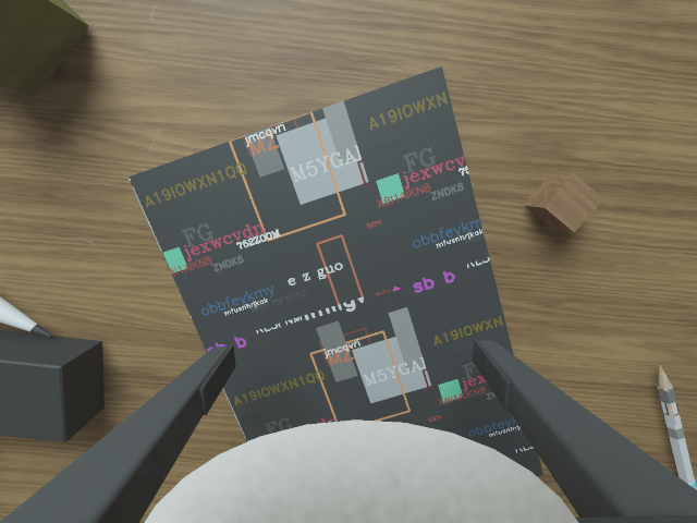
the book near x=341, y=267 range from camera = 16.9 centimetres
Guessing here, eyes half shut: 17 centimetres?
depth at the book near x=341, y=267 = 16.9 centimetres
